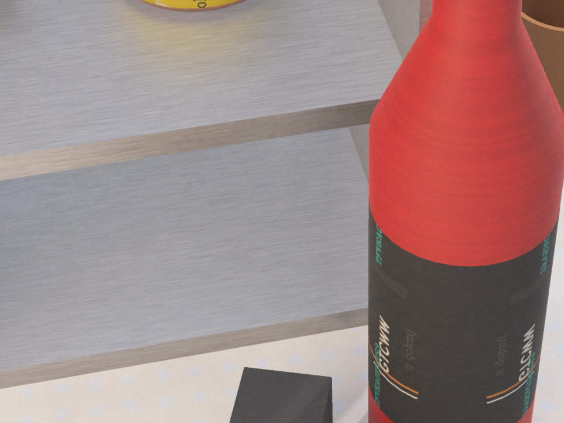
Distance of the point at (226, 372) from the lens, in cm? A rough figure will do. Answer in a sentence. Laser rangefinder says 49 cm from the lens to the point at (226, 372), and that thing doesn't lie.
No need to estimate: it's 49 cm.
